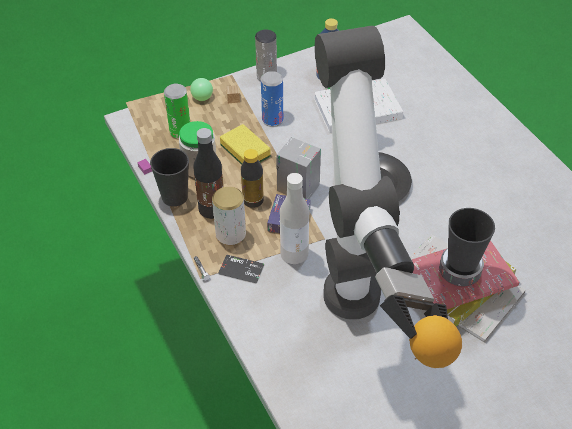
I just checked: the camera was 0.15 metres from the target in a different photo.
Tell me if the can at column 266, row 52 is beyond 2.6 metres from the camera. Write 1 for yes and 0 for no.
0
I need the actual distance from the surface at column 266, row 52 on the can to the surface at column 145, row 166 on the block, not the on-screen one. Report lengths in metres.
Around 0.4 metres
